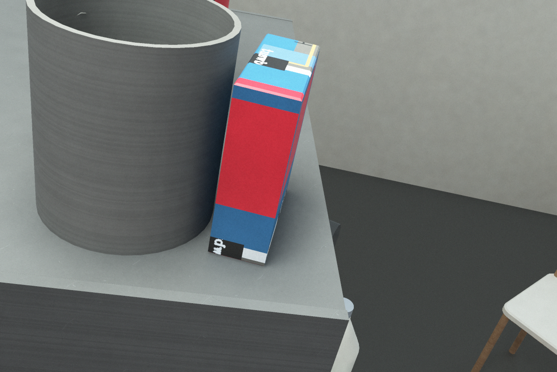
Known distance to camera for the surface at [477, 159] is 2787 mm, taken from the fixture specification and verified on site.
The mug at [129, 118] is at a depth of 173 mm.
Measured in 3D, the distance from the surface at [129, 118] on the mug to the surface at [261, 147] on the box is 43 mm.
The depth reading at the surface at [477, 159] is 2787 mm.
